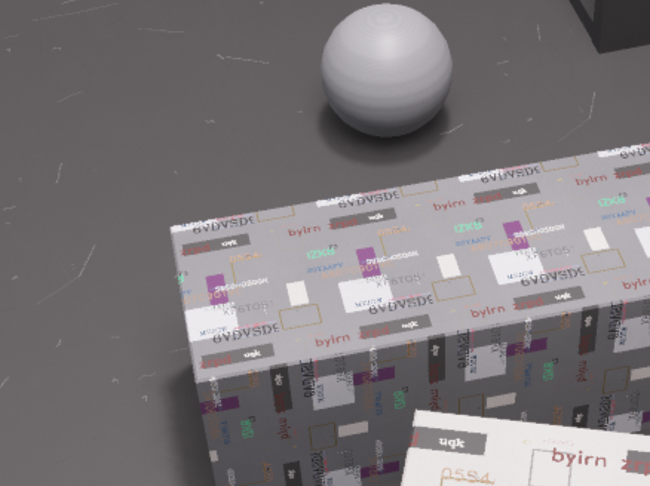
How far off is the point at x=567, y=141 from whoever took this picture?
641 mm
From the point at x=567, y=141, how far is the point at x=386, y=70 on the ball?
90 mm
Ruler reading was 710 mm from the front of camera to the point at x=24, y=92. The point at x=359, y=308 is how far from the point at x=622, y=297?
88 mm
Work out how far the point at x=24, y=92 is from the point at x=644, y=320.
341 mm
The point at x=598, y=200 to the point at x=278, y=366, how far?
133 mm
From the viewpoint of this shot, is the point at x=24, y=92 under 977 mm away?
yes
